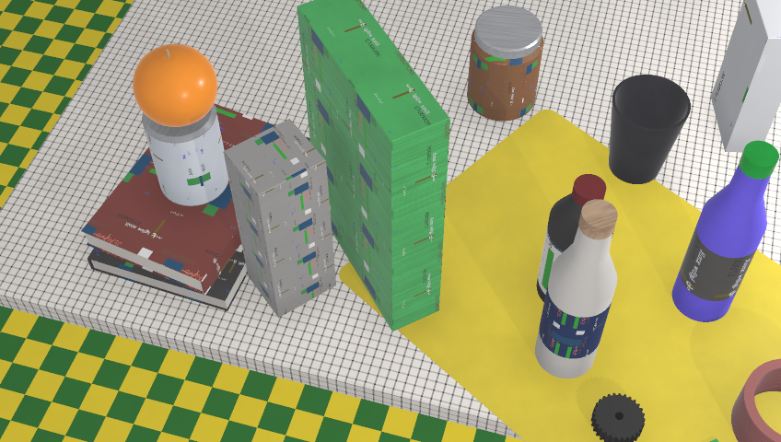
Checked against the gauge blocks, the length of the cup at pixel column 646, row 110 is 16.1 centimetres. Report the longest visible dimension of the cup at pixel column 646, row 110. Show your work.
Physical size: about 16.1 cm (from the question)
Answer: 16.1 cm
